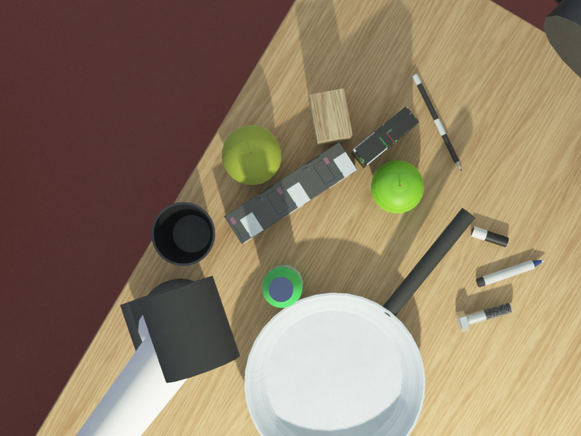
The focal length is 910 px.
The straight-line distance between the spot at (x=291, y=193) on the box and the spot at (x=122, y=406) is 411 millimetres.
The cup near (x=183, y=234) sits 1257 millimetres from the camera.
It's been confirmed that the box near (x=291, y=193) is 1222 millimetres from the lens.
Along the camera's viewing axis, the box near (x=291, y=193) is 1222 millimetres out.
